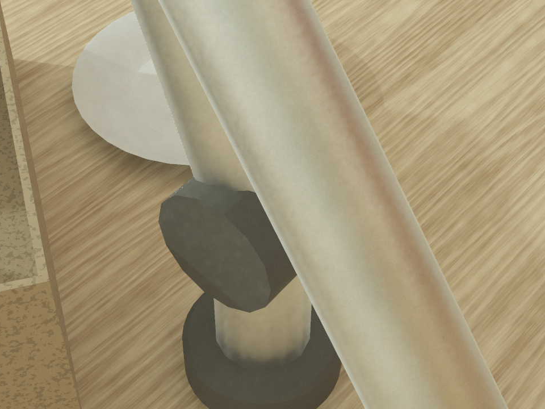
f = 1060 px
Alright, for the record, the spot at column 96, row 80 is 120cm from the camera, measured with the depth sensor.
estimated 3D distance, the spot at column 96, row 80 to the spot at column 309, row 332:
44cm
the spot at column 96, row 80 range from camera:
120cm
